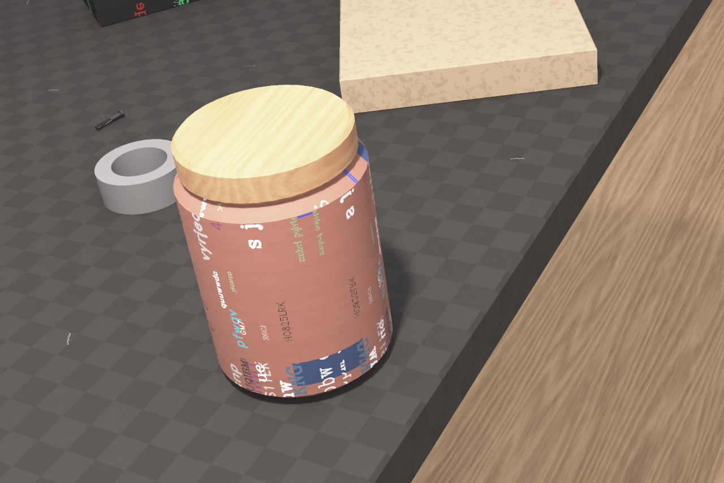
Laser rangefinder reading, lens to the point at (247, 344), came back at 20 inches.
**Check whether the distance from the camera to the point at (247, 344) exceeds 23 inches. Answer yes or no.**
No

